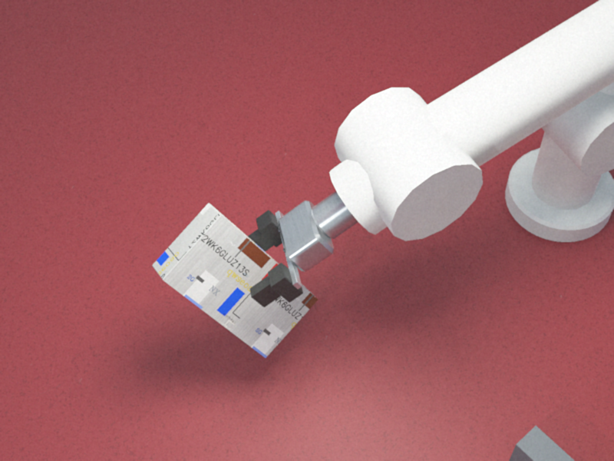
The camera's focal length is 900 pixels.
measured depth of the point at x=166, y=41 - 144 centimetres
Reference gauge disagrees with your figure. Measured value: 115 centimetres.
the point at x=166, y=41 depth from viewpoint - 115 centimetres
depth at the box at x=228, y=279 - 78 centimetres
